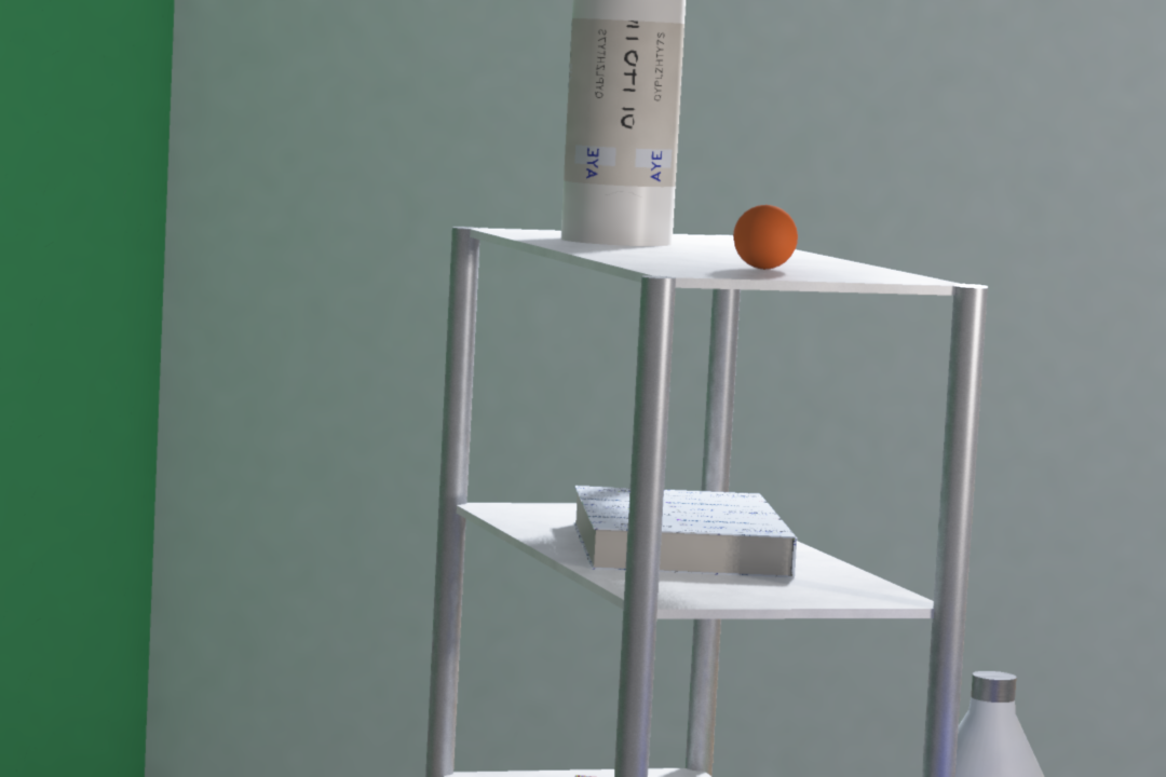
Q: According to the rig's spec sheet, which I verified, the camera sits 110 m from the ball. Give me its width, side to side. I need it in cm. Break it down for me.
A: 110 m can't be right, so I'll go by the picture.
Depth ~ 194.5 cm
Edges: (733, 237), (797, 237)
Apparent size = 797 - 733 = 64 px
Focal length ~ 3170 px
True size = depth * apparent size / focal length = 194.5 * 64 / 3170 = 3.9 cm
